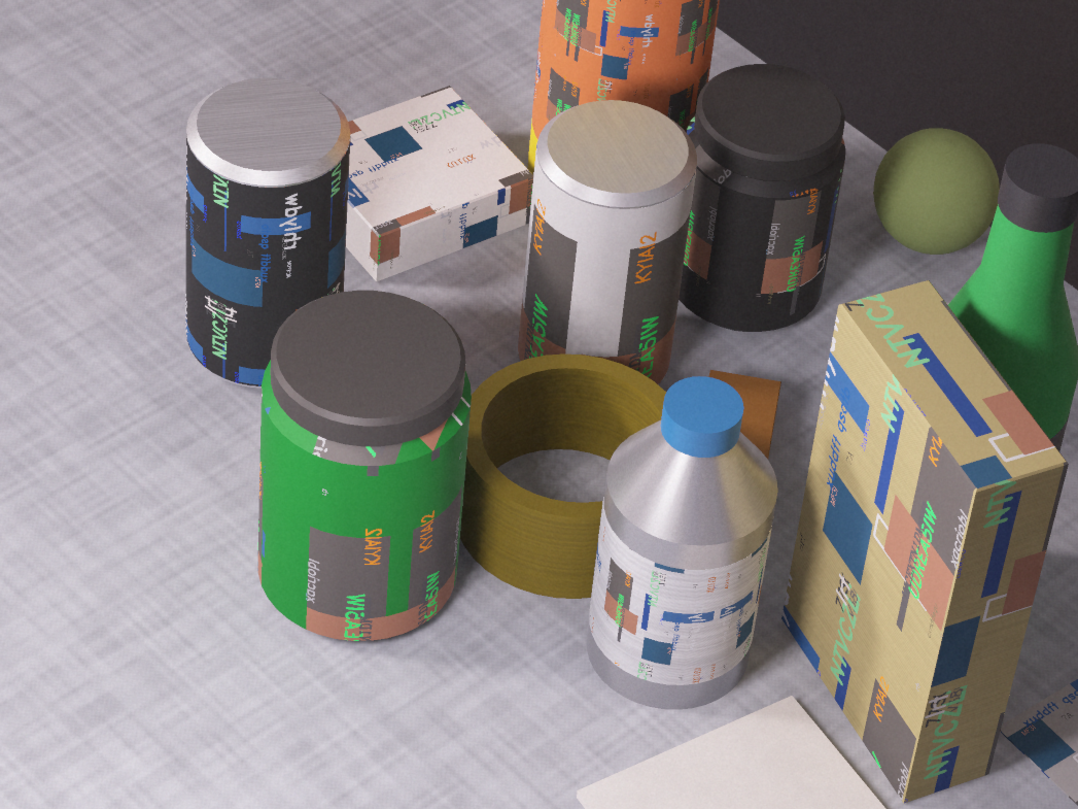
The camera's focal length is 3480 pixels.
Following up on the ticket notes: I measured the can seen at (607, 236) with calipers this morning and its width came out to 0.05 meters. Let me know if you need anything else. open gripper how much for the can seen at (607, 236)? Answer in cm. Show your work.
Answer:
True size = 5.0 cm (given)
No estimate is needed, so the answer is 5.0 cm.
